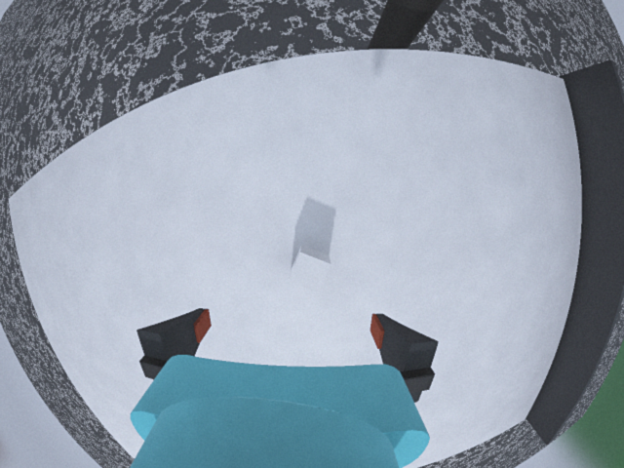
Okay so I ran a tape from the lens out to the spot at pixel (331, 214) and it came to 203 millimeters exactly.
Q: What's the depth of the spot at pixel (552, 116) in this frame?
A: roughly 178 millimeters
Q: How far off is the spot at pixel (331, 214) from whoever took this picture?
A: 203 millimeters
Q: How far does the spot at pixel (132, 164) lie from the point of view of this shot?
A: roughly 193 millimeters
